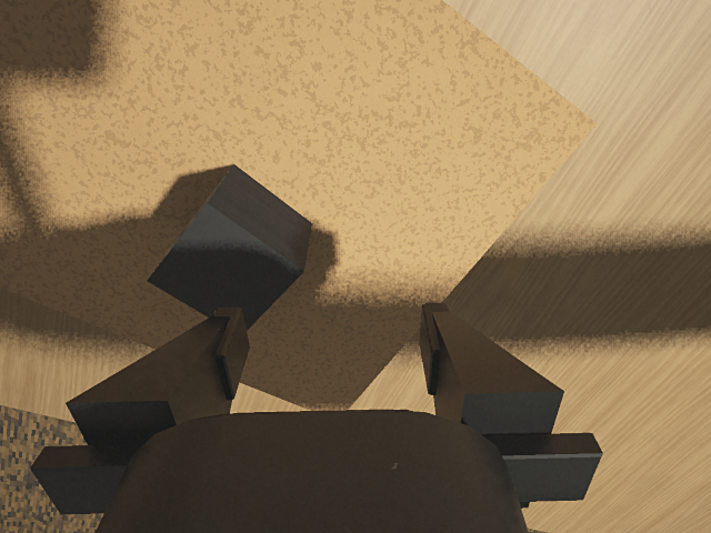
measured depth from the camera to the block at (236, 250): 15.7 cm.
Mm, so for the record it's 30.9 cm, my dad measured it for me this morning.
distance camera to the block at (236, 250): 30.9 cm.
